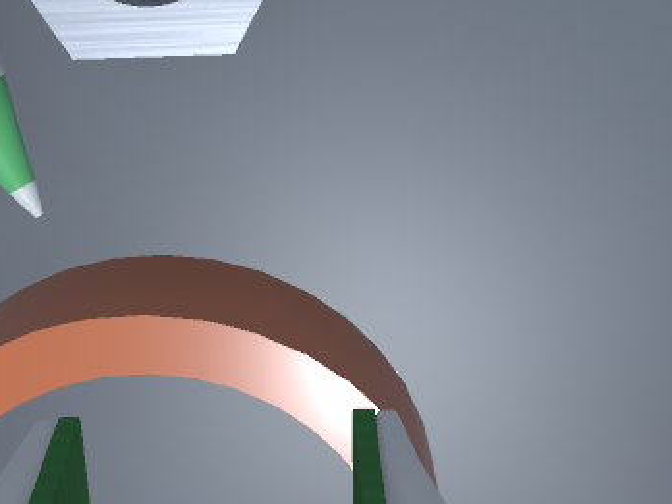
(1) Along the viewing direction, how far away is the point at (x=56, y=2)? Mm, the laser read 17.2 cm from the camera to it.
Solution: 17.2 cm
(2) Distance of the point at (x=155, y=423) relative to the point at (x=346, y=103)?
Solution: 7.7 cm
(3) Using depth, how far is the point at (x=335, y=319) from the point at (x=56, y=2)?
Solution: 8 cm
